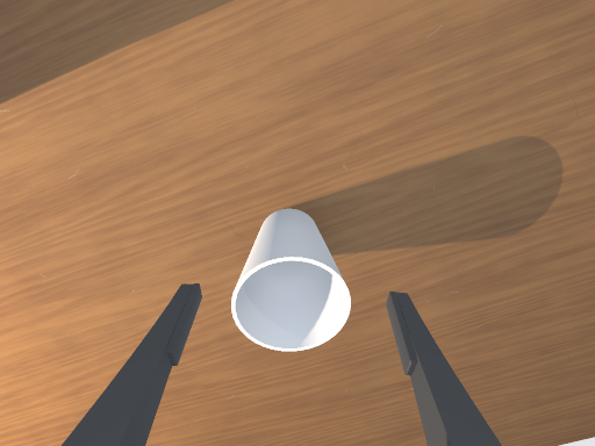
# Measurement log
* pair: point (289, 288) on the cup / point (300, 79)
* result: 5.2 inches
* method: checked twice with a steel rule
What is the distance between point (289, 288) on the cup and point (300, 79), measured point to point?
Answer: 5.2 inches
